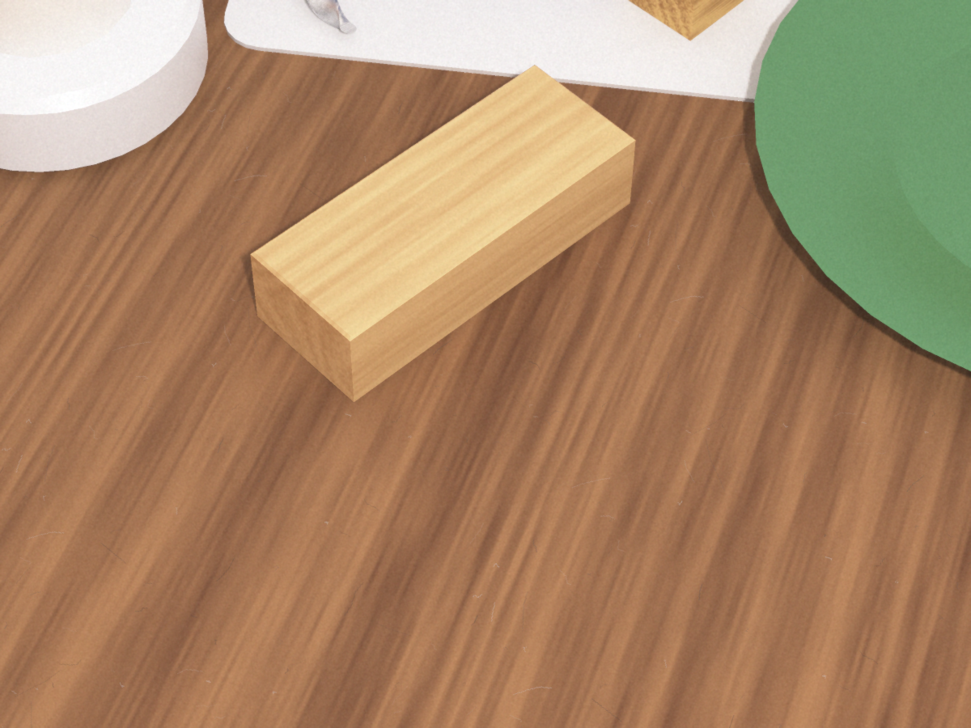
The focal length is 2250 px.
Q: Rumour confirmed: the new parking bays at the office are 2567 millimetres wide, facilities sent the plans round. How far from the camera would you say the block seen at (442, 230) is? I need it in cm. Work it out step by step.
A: Real size ≈ 12.5 cm
Opposite edges: (285, 340), (599, 113)
Size in pixels = sqrt((599 - 285)^2 + (340 - 113)^2) = 387 px
Distance = focal length * real size / size in pixels = 2250 * 12.5 / 387 = 72.7 cm
